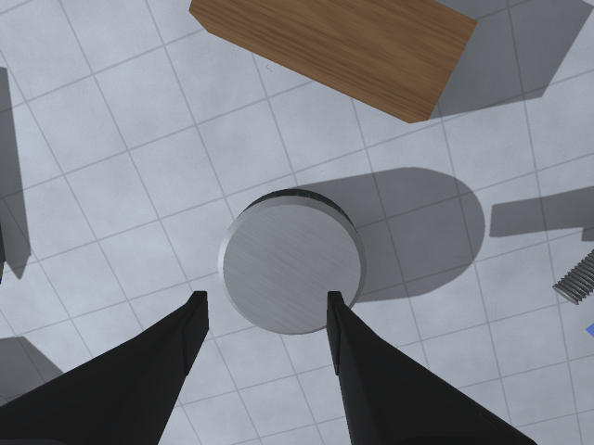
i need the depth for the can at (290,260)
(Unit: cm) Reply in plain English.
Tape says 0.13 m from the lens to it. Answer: The depth of the can at (290,260) is 13 cm.
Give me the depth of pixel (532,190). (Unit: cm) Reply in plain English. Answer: Seen from the camera, pixel (532,190) lies at a depth of 14.5 cm.
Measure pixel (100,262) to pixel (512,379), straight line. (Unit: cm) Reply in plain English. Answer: A straight line from pixel (100,262) to pixel (512,379) would be 22.2 cm long.
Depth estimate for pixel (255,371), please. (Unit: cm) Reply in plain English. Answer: The camera depth at pixel (255,371) is 17.4 cm.
